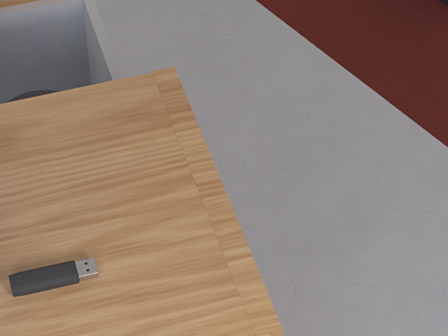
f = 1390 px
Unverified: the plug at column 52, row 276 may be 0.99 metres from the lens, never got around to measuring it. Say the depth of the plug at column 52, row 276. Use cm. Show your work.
Actual size: about 5.2 cm
Opposite edges: (10, 286), (96, 267)
Size in the image = sqrt((96 - 10)^2 + (286 - 267)^2) = 88 px
Distance = focal length * actual size / size in the image = 1390 * 5.2 / 88 = 82.1 cm
